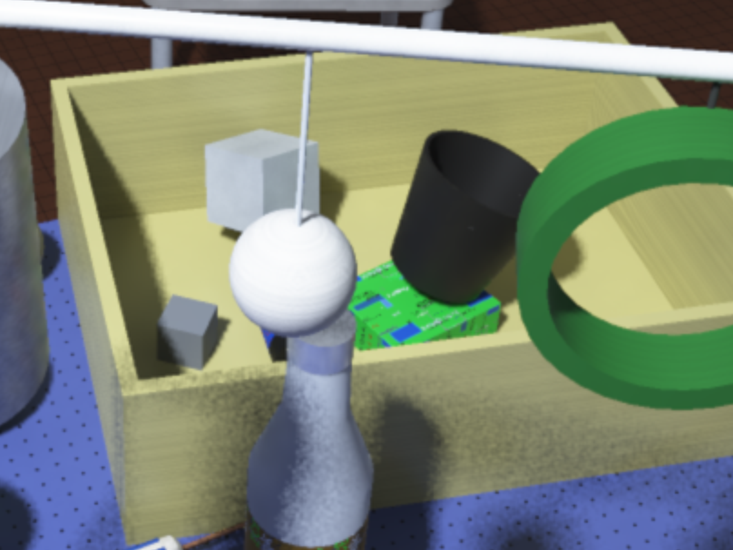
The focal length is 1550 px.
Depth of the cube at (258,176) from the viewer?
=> 101.5 centimetres
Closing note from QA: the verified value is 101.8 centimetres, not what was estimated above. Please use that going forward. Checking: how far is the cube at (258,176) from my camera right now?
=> 101.8 centimetres
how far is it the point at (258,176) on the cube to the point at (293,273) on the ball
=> 55.6 centimetres
